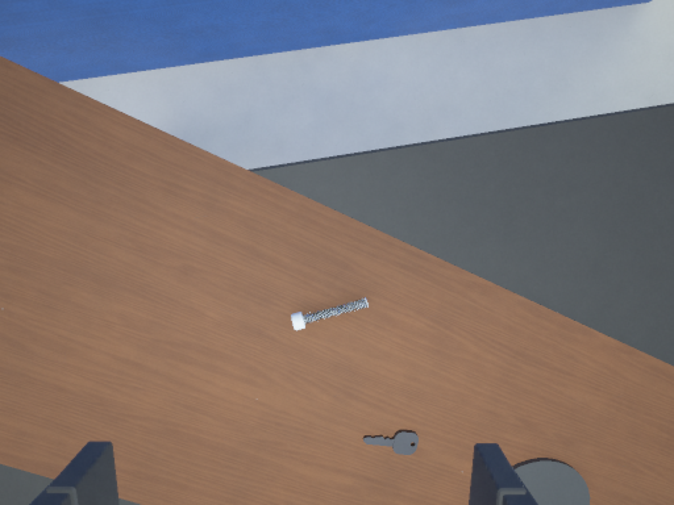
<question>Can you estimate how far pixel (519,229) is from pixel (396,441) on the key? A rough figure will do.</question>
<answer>19 cm</answer>
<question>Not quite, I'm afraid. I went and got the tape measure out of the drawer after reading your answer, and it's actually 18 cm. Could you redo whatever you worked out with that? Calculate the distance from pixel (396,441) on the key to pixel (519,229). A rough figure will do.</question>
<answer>18 cm</answer>
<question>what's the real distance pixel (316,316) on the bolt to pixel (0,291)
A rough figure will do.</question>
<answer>20 cm</answer>
